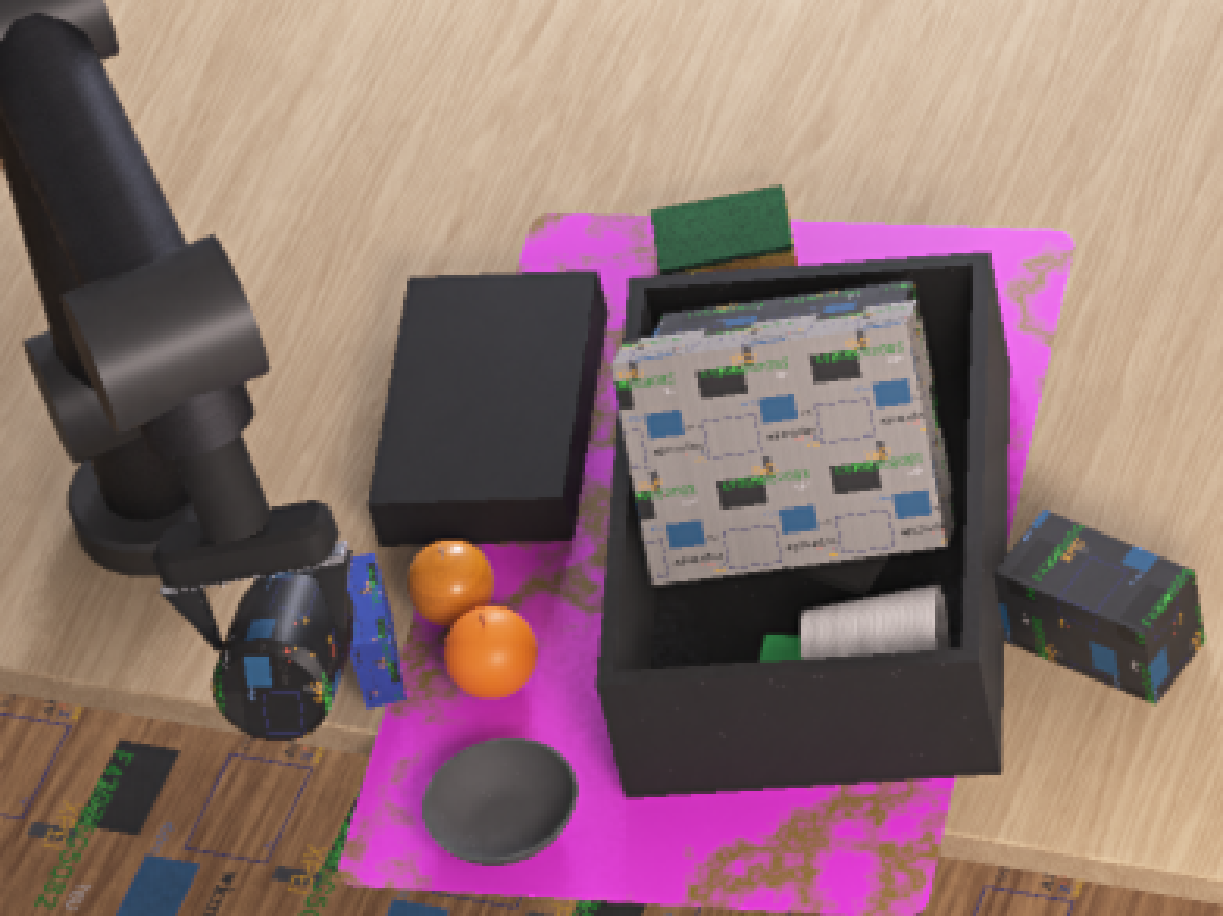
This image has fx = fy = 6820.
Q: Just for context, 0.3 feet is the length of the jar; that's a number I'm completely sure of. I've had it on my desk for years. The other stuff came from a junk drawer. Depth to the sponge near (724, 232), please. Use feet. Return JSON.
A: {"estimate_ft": 13.3}
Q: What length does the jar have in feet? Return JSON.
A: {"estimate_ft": 0.3}
